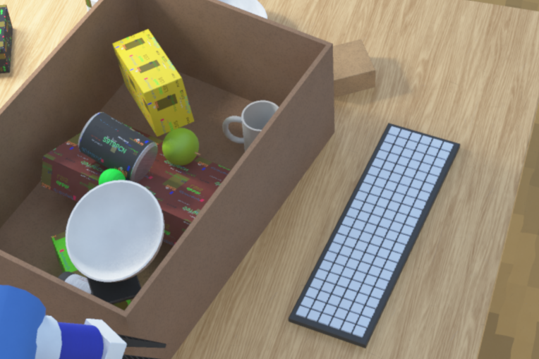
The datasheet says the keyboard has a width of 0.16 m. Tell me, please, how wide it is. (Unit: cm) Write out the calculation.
Physical span: about 16.0 cm (as stated)
Answer: 16.0 cm
